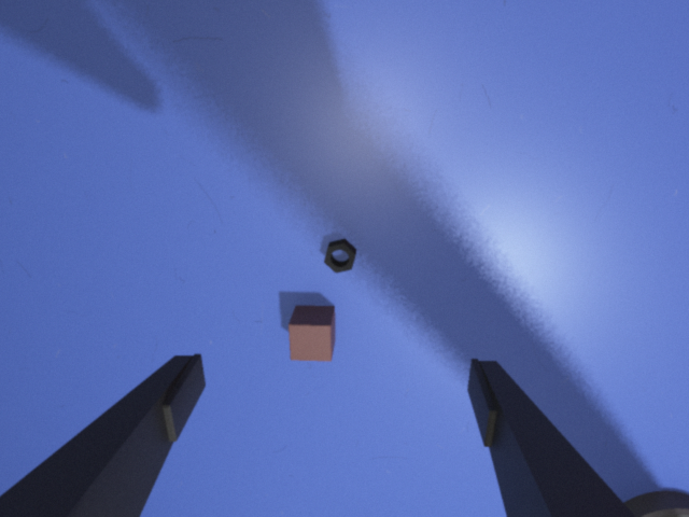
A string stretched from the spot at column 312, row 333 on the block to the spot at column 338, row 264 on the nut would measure 49 millimetres.
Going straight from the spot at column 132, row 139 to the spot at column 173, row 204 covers 46 millimetres.
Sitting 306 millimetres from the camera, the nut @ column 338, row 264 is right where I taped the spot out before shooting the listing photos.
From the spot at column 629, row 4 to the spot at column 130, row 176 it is 314 millimetres.
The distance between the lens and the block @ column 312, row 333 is 302 millimetres.
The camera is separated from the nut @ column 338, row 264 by 306 millimetres.
